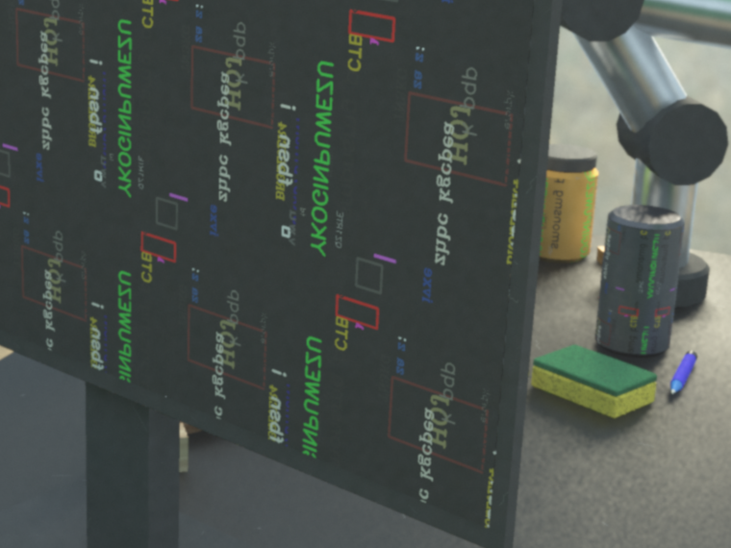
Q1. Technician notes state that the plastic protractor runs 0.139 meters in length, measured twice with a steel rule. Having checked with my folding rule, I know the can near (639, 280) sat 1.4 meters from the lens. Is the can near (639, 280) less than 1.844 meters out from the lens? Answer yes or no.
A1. Yes.

